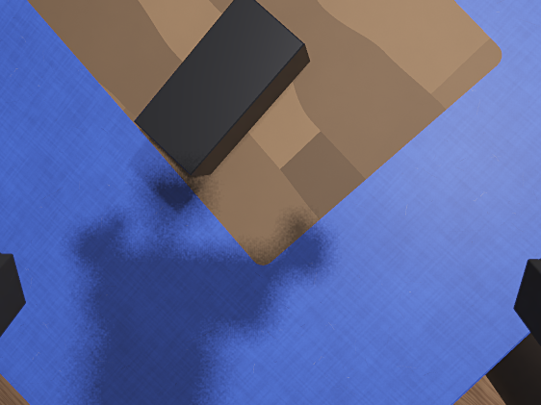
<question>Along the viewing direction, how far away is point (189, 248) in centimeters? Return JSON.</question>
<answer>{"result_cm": 33}</answer>
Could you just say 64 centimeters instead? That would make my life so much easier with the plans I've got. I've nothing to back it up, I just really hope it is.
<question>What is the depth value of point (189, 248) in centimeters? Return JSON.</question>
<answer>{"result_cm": 33}</answer>
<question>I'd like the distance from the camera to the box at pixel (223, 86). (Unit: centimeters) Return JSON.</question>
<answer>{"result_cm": 27.3}</answer>
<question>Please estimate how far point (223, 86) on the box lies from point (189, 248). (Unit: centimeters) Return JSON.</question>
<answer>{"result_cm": 12.1}</answer>
